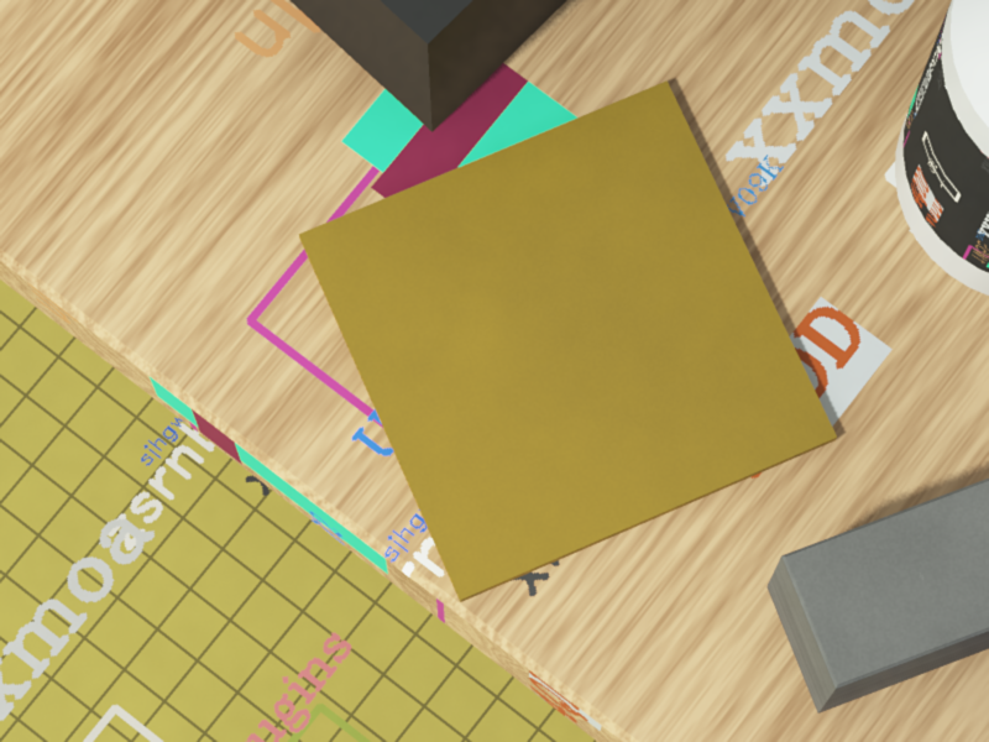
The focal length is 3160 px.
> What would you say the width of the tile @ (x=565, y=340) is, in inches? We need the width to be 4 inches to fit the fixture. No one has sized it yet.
3.6
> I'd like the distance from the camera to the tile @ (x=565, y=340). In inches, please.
27.6
